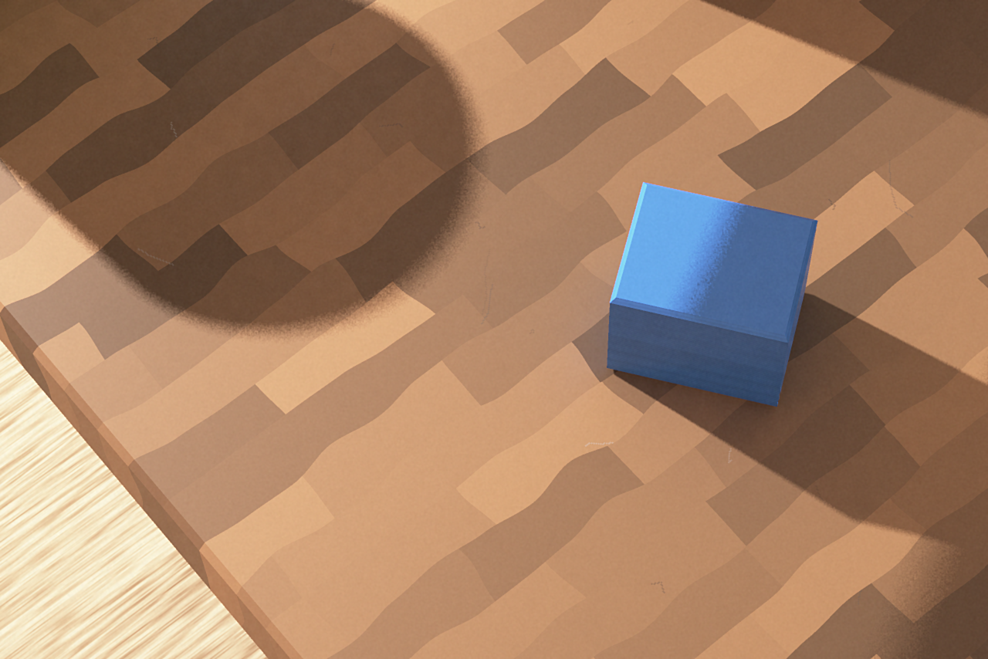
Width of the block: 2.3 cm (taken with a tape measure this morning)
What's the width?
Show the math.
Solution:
Physical span ≈ 2.3 cm (from the question)
Answer: 2.3 cm
